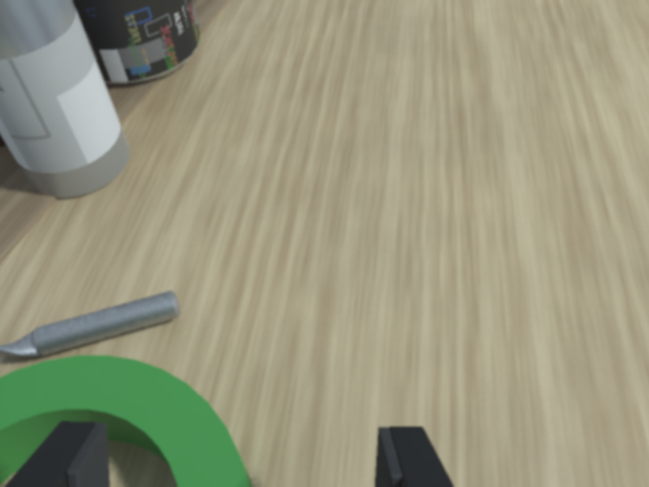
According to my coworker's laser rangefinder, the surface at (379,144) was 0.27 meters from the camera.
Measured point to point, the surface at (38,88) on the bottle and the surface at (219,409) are 0.13 meters apart.
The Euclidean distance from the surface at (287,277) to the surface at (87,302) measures 0.08 meters.
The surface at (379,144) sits 0.27 meters from the camera.
